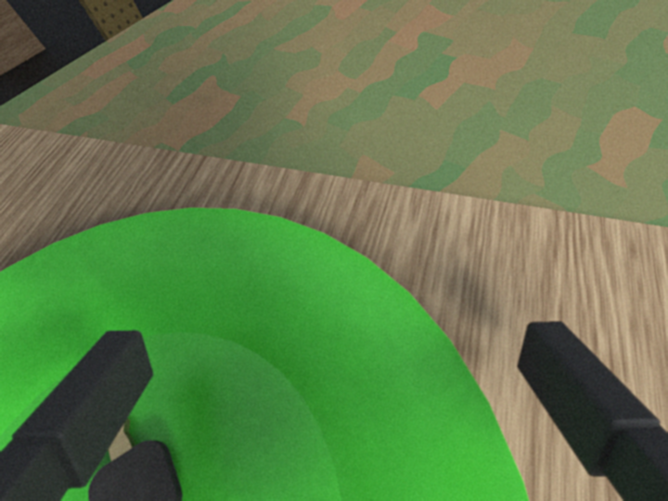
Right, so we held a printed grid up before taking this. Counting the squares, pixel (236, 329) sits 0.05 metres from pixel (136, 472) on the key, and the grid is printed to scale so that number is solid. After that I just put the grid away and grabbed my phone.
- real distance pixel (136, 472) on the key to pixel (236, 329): 0.05 metres
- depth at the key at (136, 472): 0.108 metres
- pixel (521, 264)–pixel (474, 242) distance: 0.019 metres
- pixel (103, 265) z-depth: 0.139 metres
